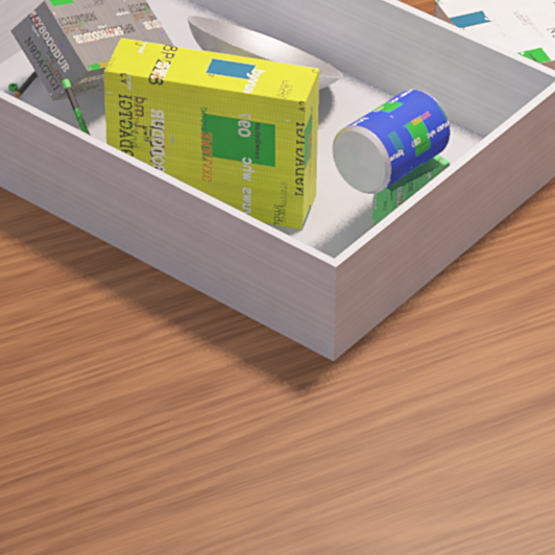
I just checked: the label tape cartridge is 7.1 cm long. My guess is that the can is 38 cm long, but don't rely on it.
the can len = 13 cm
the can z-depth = 314 cm
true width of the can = 7 cm
